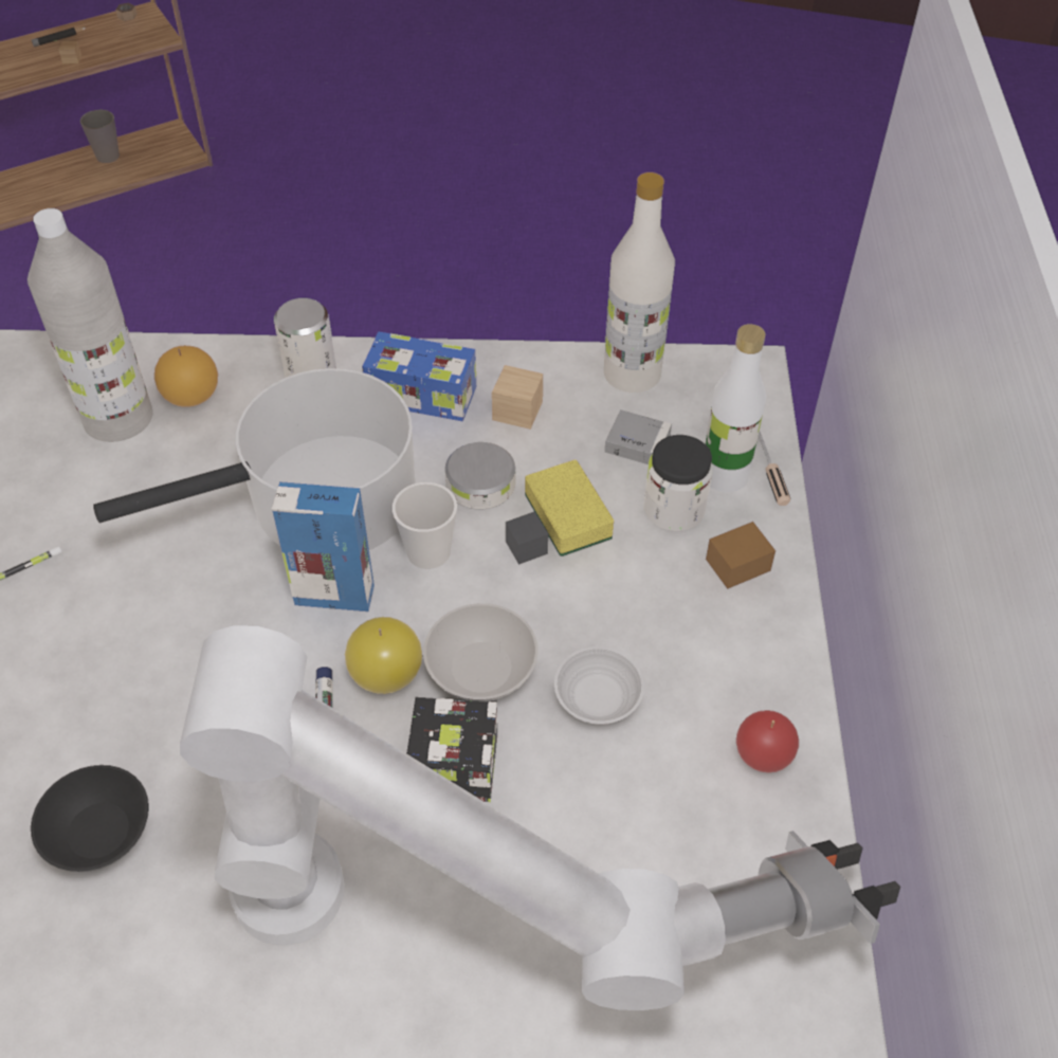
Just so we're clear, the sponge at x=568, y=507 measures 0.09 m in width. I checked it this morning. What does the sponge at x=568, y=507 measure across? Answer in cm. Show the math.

Physical size = 9.0 cm (as stated)
No estimate is needed, so the answer is 9.0 cm.
